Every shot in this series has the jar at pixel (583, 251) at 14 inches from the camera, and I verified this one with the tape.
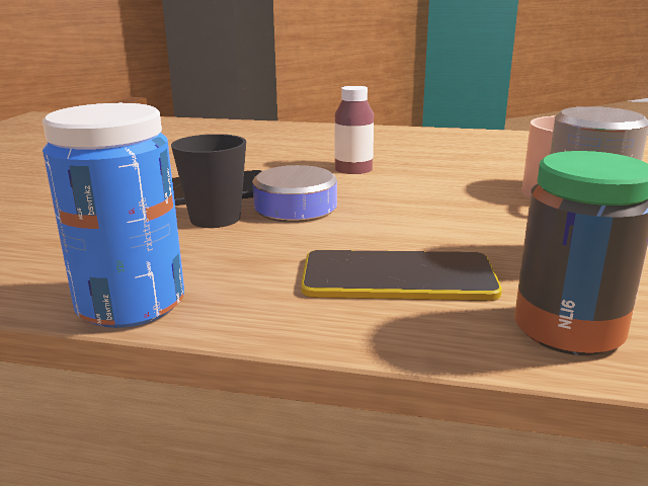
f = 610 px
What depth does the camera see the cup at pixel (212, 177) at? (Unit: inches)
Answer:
22.2 inches
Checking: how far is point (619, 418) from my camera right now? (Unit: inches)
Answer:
13.7 inches
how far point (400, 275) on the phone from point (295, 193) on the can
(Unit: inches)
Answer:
6.3 inches
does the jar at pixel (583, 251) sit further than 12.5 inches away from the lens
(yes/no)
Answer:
yes
